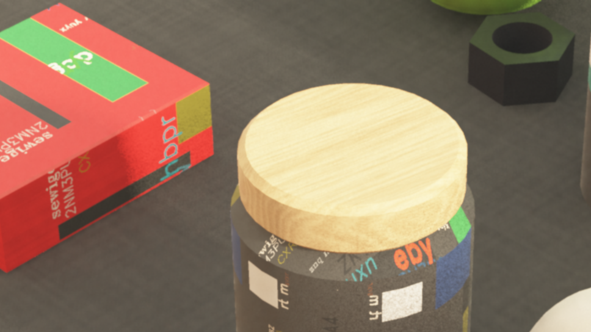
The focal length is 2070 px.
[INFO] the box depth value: 64.9 cm
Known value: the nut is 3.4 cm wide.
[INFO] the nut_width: 3.4 cm
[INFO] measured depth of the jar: 48.4 cm
